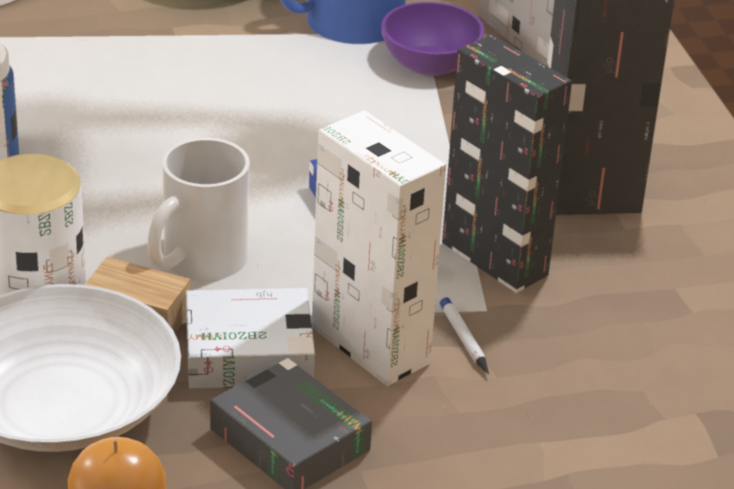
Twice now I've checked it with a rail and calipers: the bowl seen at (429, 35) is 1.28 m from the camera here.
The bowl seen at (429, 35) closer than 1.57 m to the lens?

Yes.

